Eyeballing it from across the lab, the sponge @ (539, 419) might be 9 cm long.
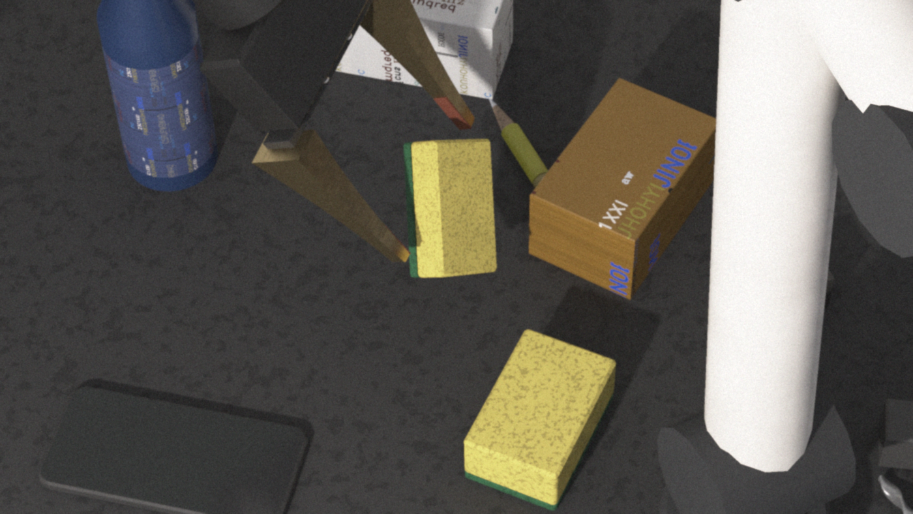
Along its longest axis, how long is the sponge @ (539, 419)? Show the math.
Depth ≈ 133.3 cm
Edge pixels: (502, 491), (575, 345)
Size in pixels = √((575 - 502)² + (491 - 345)²) = 163 px
Focal length ≈ 2110 px
Physical size = depth · size in pixels / focal length = 133.3 · 163 / 2110 = 10.3 cm
